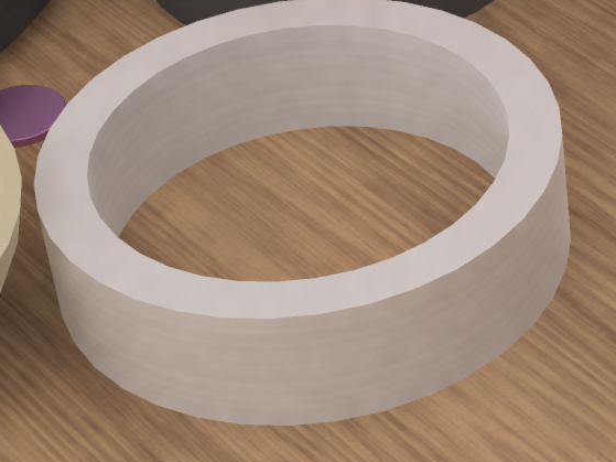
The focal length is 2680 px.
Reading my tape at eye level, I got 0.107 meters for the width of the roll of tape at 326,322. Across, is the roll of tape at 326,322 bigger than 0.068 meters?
Yes.
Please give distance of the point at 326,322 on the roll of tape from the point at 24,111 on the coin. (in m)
0.137
